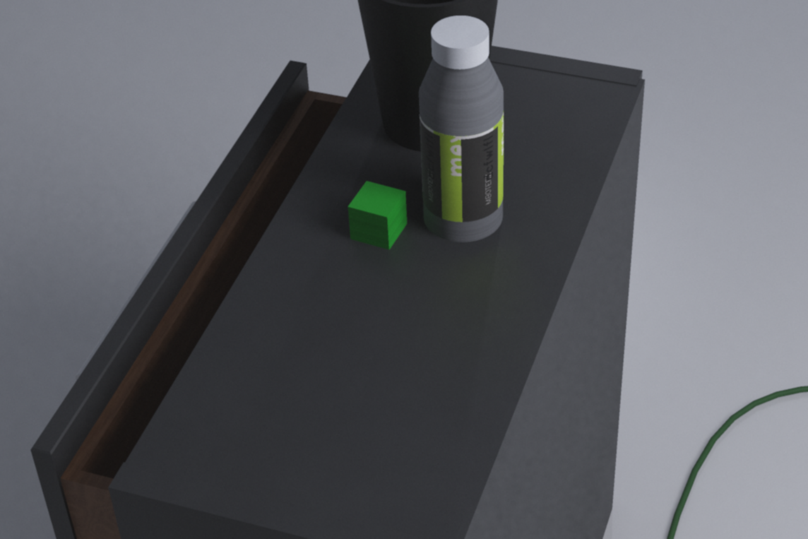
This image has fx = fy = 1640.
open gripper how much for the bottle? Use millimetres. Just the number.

45

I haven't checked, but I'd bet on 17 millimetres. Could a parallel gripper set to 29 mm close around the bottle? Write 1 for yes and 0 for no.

0

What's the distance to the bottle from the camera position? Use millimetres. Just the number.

866

